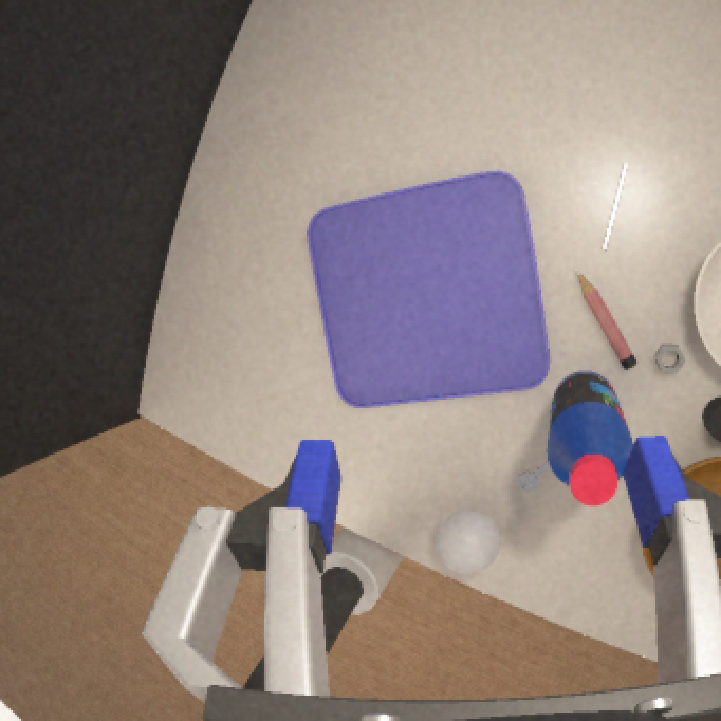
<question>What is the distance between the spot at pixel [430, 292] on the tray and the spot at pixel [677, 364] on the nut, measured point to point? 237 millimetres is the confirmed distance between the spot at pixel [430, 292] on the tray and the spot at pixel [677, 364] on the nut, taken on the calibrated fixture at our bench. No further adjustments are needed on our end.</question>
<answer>237 millimetres</answer>
